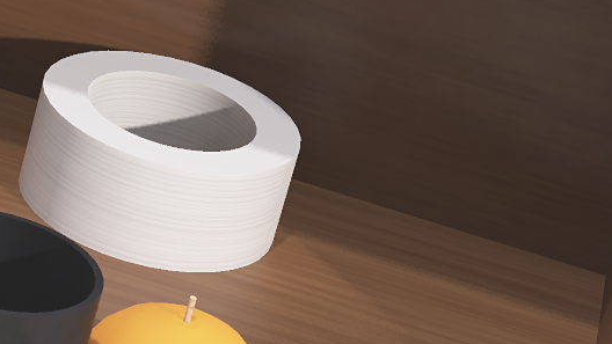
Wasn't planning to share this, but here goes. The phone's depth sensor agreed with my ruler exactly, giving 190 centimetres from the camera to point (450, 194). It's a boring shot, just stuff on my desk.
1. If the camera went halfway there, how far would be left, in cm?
95
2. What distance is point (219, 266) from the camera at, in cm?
177
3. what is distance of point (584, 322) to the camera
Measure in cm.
184
